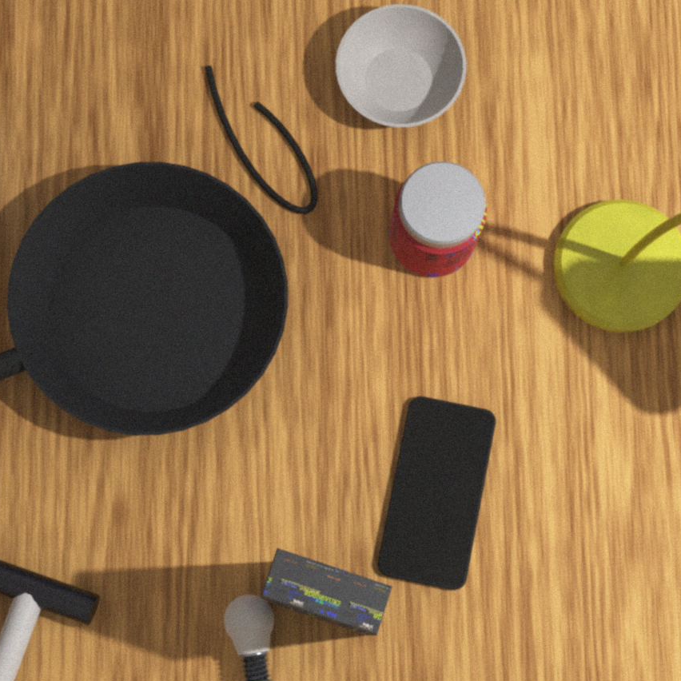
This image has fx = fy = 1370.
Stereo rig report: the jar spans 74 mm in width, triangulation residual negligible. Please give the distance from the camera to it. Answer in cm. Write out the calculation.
Physical size = 7.4 cm (as stated)
Opposite edges: (394, 204), (479, 233)
Apparent size = sqrt((479 - 394)**2 + (233 - 204)**2) = 90 px
Depth = focal length * physical size / apparent size = 1370 * 7.4 / 90 = 112.6 cm
